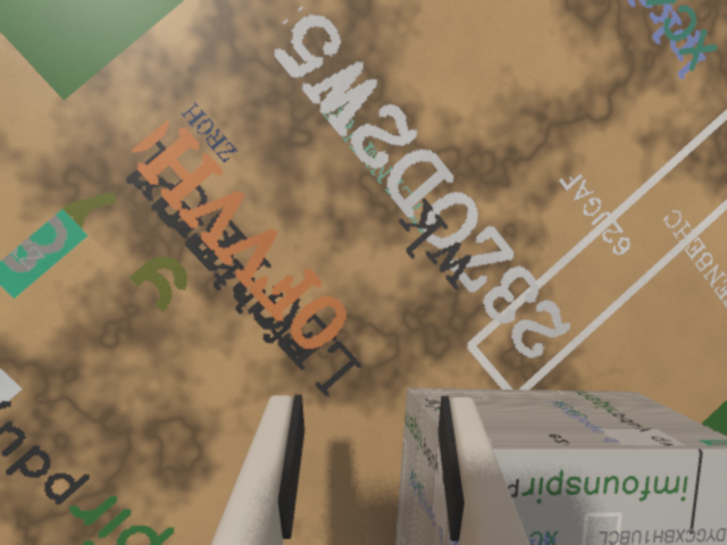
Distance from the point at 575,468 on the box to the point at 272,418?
83 mm
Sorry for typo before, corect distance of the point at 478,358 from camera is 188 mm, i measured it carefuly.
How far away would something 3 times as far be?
564 mm
